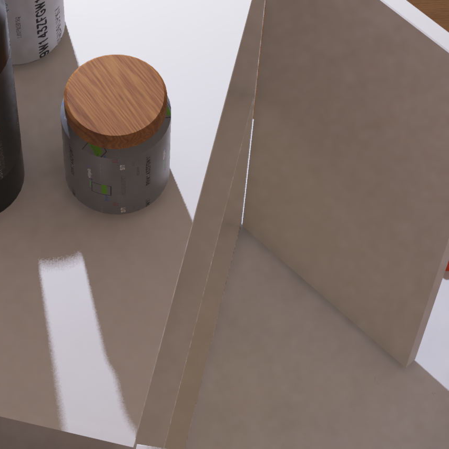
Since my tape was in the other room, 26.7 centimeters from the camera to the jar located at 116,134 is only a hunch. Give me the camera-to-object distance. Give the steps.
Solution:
Real span ≈ 7.1 cm
Endpoints: (62, 134), (170, 134)
Apparent span = 170 - 62 = 108 px
Focal length ≈ 1640 px
Distance from the camera = focal length × real span / apparent span = 1640 × 7.1 / 108 = 107.8 cm
